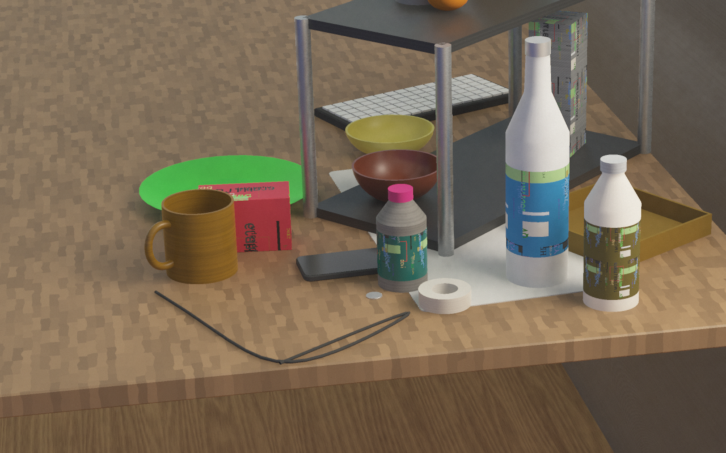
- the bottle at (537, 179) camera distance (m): 2.19
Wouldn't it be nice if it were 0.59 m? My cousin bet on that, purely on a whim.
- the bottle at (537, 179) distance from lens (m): 2.19
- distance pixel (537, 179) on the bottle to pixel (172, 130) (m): 0.83
